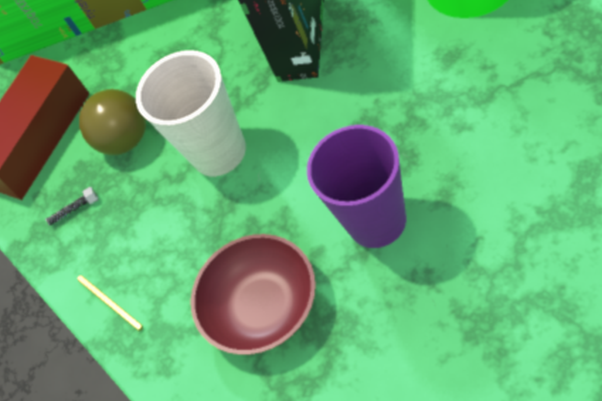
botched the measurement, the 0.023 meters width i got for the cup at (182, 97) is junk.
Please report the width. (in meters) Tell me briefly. 0.061 meters or so.
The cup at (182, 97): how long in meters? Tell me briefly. Around 0.103 meters, longest side.
